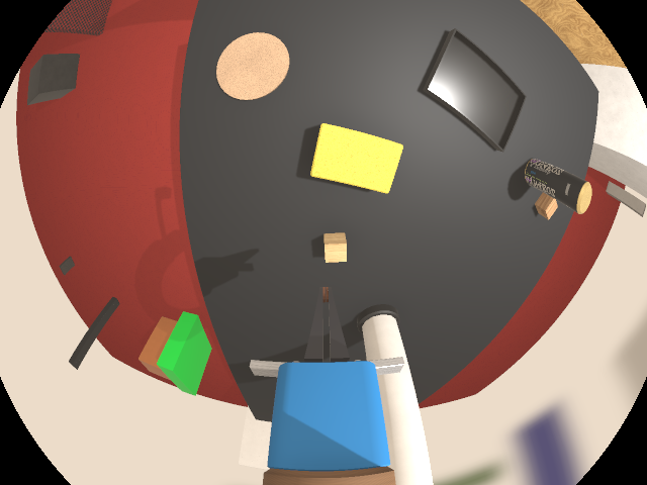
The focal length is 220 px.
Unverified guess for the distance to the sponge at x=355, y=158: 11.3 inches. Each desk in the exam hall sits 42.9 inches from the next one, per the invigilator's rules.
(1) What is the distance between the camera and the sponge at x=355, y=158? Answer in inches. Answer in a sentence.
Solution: It's about 9.4 inches away.
